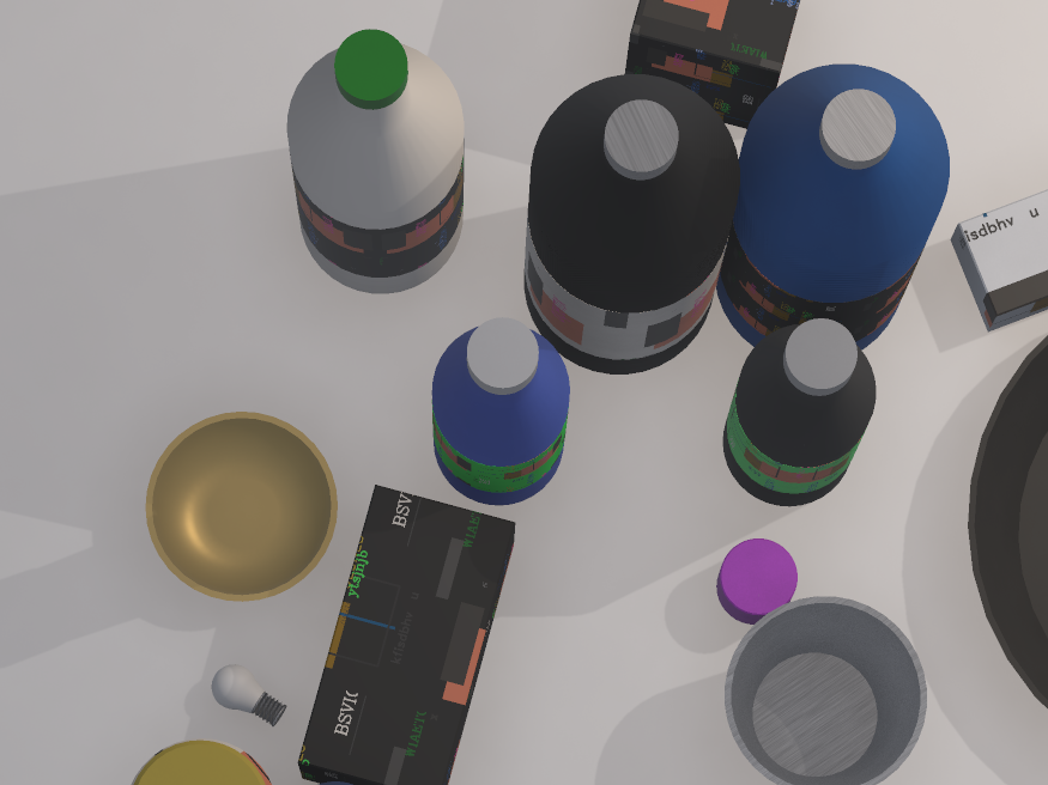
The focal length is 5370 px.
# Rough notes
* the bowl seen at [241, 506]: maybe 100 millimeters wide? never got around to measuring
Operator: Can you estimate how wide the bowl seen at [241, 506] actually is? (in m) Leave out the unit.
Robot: 0.09
